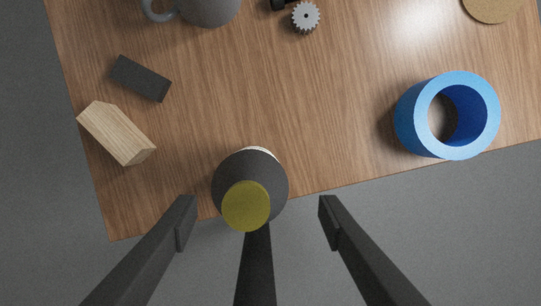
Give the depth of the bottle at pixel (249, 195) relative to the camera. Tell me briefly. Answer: Around 161 millimetres.
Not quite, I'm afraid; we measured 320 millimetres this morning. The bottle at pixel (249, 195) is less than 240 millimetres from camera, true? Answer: no
